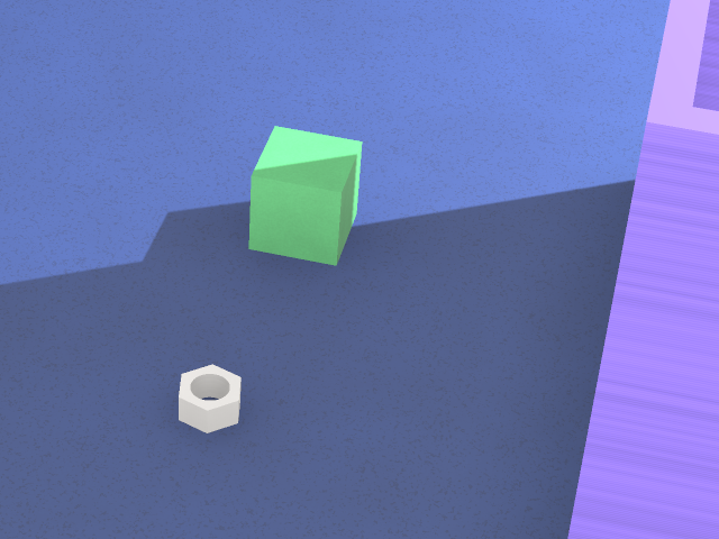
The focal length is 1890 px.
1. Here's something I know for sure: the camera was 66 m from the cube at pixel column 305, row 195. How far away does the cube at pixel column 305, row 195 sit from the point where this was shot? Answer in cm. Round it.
66 m can't be right. It looks like about 66 cm.
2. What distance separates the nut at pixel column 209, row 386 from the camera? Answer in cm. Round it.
It's about 61 cm away.
